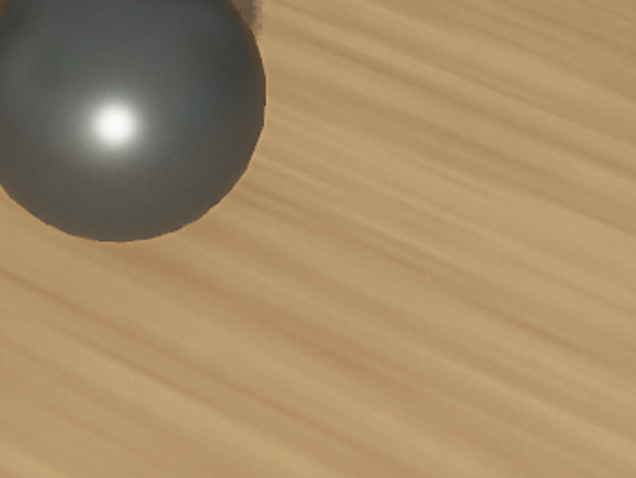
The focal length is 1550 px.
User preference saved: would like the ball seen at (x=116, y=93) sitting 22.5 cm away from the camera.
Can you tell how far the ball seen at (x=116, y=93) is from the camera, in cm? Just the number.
26.9

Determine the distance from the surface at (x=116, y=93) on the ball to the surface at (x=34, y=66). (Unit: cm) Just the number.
1.6

